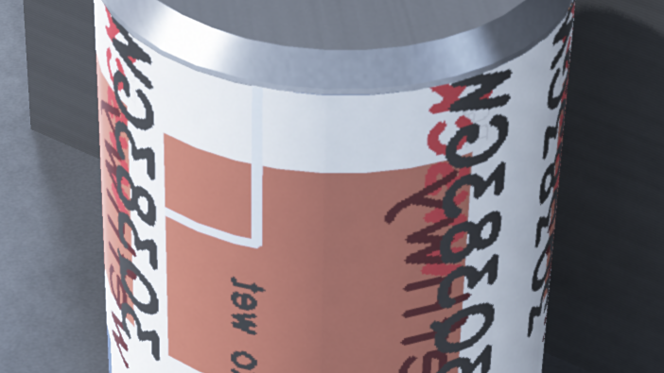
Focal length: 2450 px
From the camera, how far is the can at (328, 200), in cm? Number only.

35.6

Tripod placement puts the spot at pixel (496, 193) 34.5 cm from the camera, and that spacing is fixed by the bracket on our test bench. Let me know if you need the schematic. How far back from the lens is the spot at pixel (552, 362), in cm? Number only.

43.7

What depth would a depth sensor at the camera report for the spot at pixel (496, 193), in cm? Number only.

34.5

